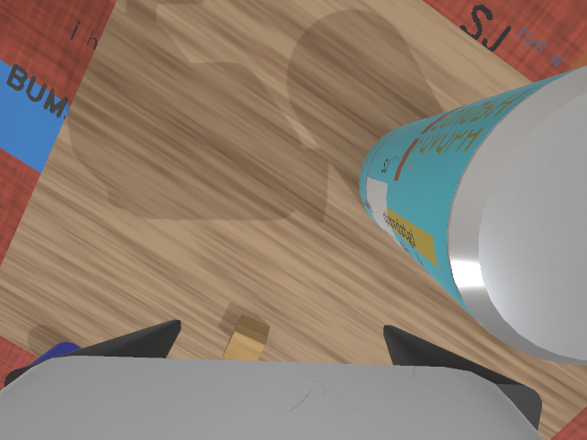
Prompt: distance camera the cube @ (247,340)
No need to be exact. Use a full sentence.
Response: The cube @ (247,340) has a depth from the camera of 18 cm.

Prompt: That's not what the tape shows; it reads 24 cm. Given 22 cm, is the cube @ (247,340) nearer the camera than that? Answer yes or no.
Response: No.

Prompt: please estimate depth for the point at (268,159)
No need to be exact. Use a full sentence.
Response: The depth at the point at (268,159) is 24 cm.

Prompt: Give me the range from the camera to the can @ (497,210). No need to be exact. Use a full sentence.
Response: The camera sees the can @ (497,210) at a depth of 8 cm.

